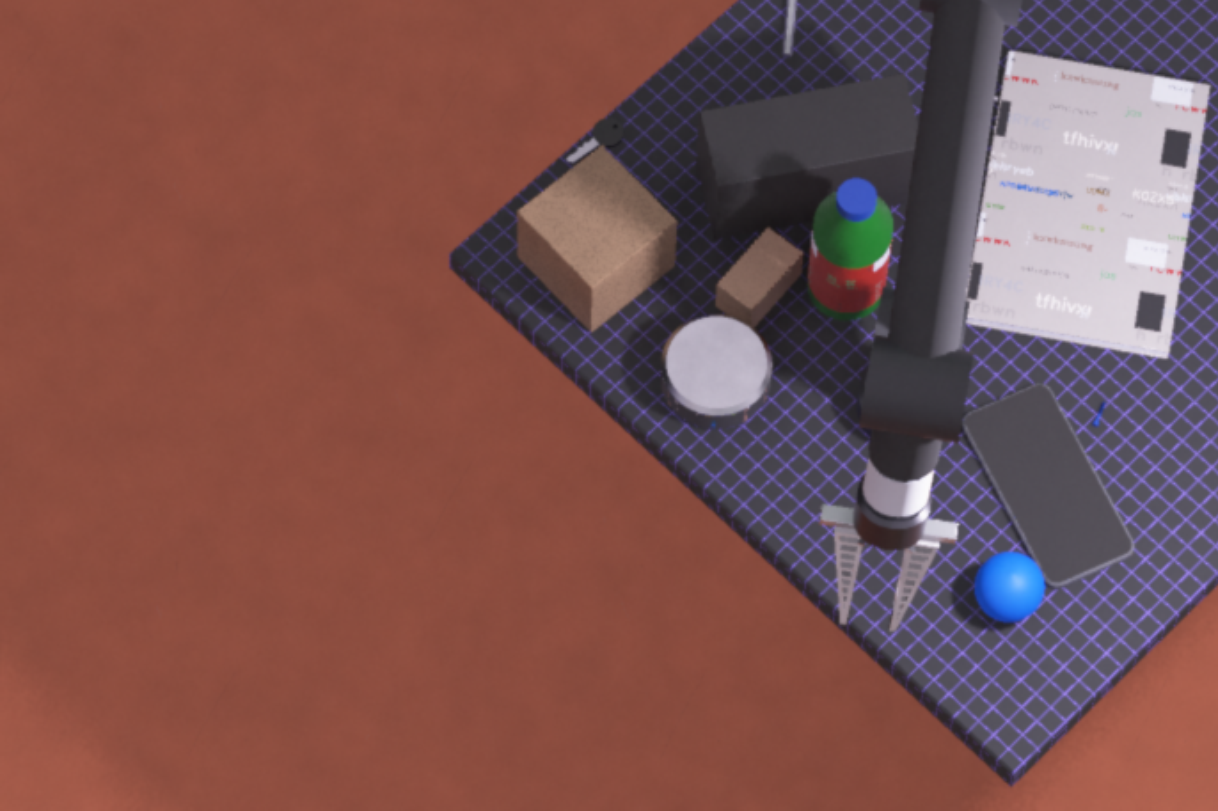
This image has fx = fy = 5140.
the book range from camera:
4.03 metres
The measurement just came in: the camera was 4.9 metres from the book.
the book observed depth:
4.9 metres
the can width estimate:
0.1 metres
